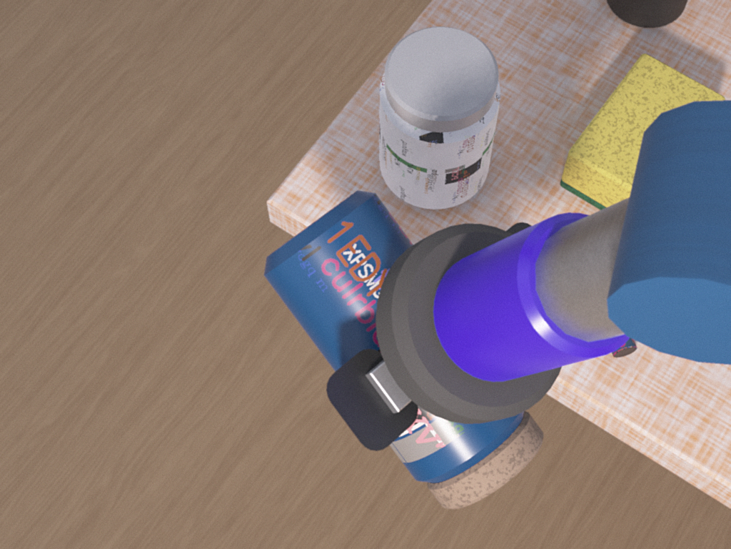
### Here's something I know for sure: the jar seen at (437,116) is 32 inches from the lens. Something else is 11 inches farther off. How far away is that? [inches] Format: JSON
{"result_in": 43}

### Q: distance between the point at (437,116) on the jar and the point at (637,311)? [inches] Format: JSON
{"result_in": 15.3}

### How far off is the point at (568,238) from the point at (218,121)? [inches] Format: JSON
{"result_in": 73.8}

